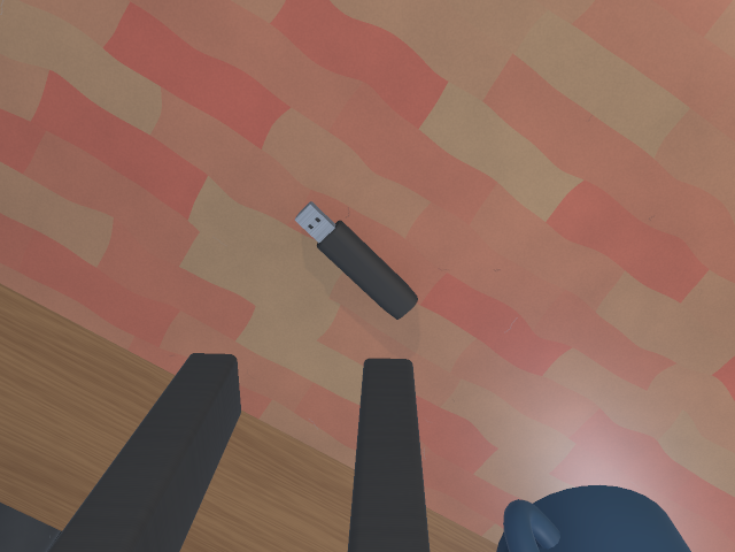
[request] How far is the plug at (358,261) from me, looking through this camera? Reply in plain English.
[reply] I'd say 7.4 inches.
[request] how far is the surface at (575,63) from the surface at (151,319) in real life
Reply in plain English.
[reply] I'd say 7 inches.
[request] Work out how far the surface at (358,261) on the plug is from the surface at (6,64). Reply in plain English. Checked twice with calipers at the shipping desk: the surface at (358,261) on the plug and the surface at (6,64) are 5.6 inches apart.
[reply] According to the information above, 5.6 inches.
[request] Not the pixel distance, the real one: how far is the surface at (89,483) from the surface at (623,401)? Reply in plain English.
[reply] Straight line: 9.9 inches.
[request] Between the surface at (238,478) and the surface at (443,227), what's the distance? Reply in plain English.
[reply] Straight line: 6.1 inches.
